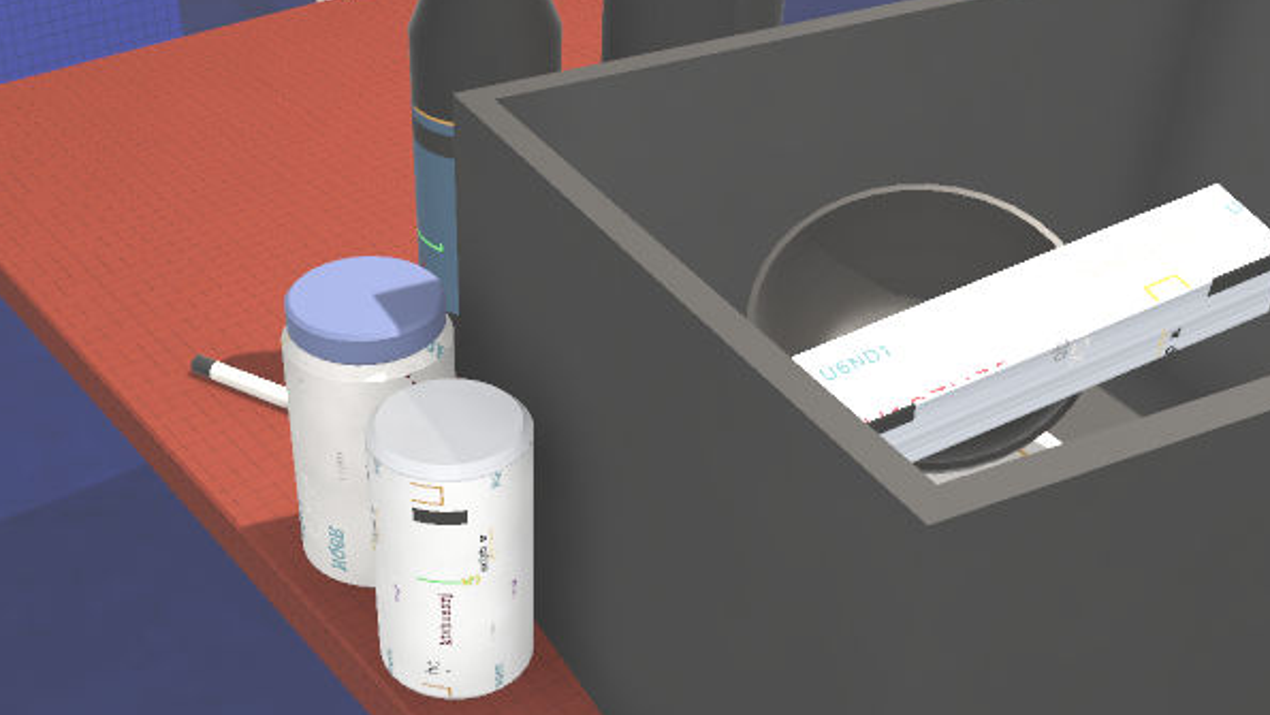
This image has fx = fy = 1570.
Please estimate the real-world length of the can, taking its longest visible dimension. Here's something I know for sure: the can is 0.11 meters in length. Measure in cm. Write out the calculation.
Physical size = 11.0 cm (your figure)
There's nothing to calculate: the length is 11.0 cm.
